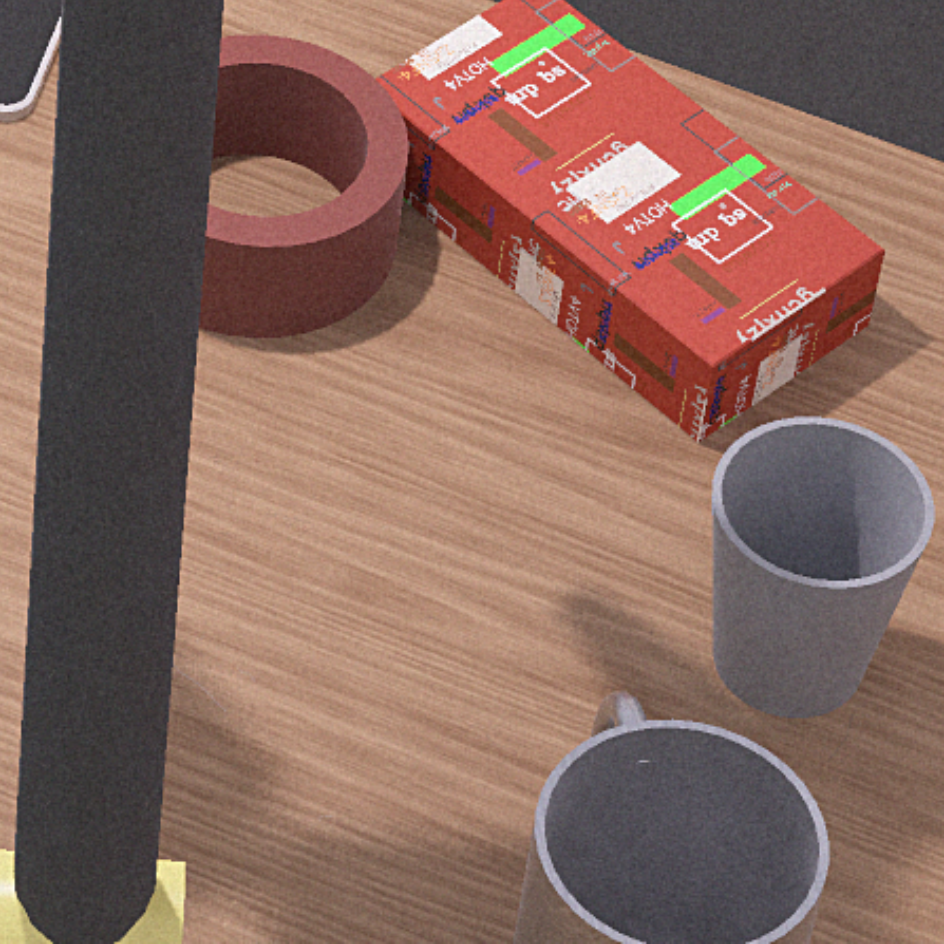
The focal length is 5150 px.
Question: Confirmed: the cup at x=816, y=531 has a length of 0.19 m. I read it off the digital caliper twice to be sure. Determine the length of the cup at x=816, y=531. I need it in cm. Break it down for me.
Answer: True size = 19.0 cm (from the question)
There's nothing to calculate: the length is 19.0 cm.
